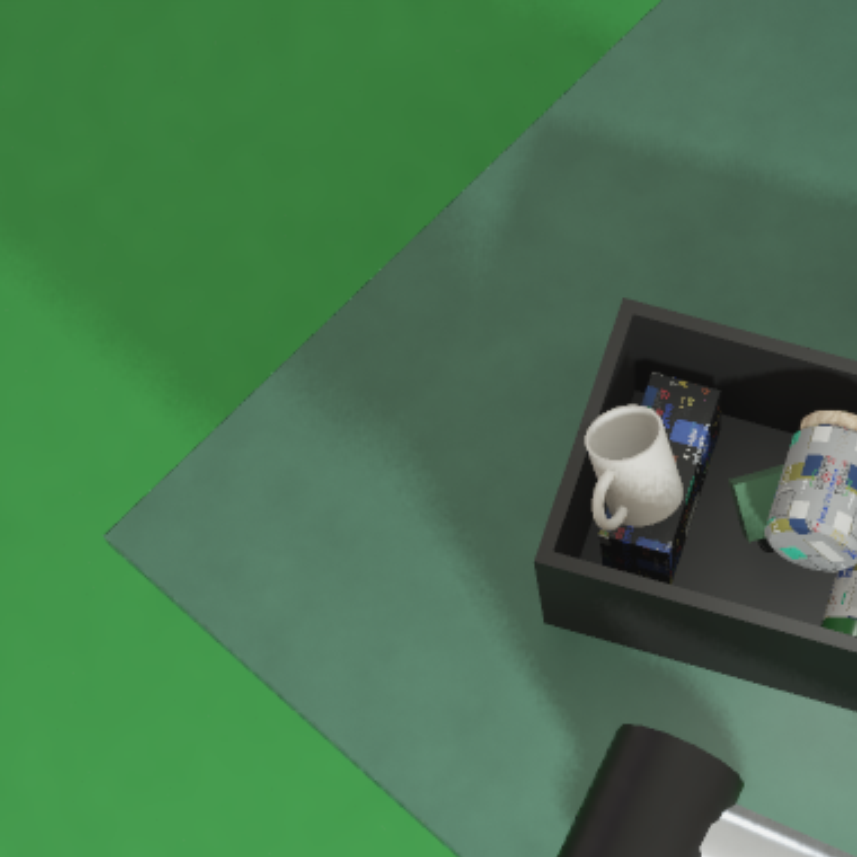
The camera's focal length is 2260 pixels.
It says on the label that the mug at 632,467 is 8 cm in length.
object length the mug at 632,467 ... 8 cm
